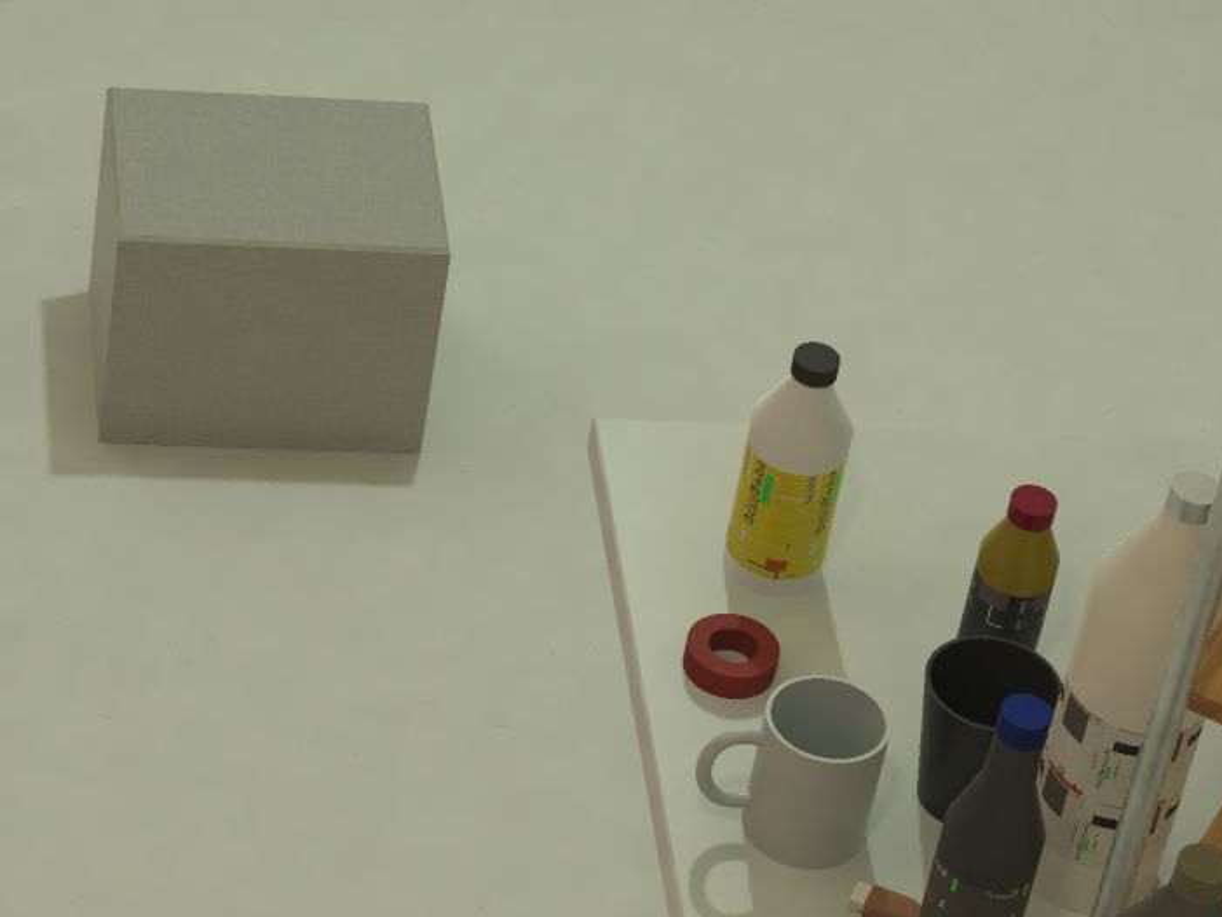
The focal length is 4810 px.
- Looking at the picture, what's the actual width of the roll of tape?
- 6 centimetres, roughly.
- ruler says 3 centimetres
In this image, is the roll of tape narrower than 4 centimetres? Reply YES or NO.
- YES
